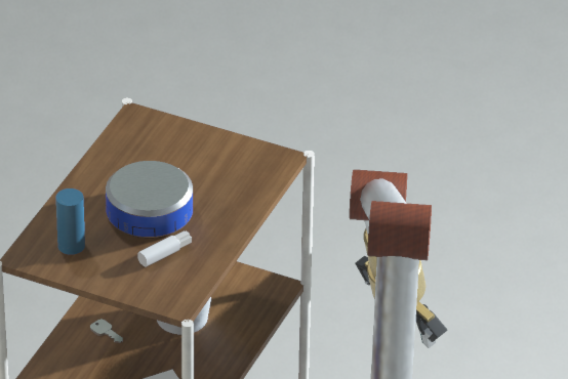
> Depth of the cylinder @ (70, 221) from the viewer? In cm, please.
It's roughly 309 cm from the lens.
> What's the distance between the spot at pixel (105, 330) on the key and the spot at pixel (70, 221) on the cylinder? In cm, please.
That's roughly 22 cm.
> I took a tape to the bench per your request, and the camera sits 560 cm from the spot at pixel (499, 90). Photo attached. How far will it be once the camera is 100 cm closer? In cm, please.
Going by the figure you gave, it's 460 cm.
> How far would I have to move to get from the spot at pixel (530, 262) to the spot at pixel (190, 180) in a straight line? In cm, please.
It comes to 213 cm.
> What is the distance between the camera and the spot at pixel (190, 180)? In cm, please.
318 cm from the camera.
